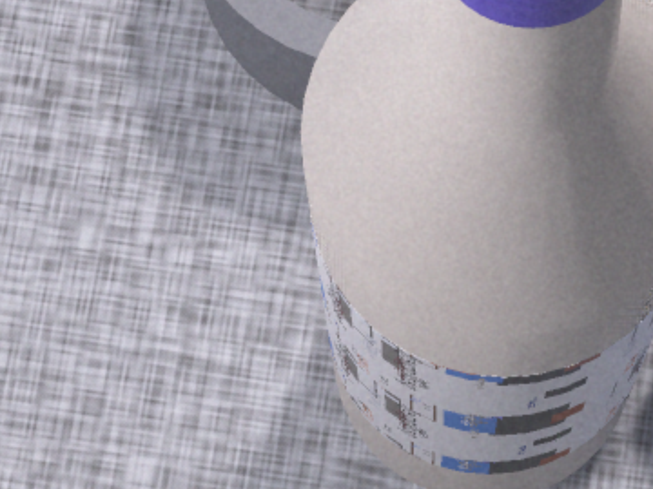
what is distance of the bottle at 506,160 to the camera 41.9 cm
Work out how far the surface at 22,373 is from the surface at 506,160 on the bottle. 25.8 cm
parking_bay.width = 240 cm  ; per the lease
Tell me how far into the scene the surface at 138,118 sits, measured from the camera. 66.5 cm
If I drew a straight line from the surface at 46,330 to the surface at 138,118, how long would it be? 6 cm
